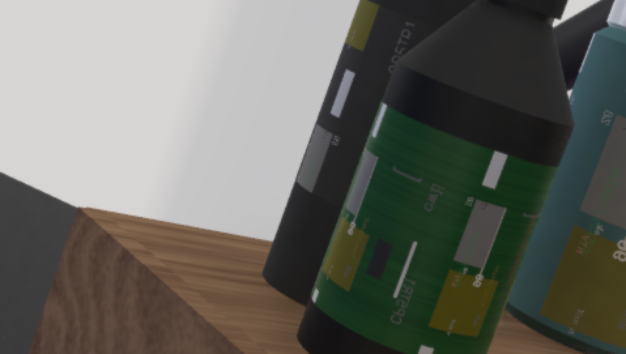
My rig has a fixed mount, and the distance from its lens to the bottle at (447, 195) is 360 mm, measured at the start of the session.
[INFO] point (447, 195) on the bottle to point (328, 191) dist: 71 mm
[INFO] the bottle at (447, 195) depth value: 360 mm
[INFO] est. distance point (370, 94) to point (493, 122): 69 mm
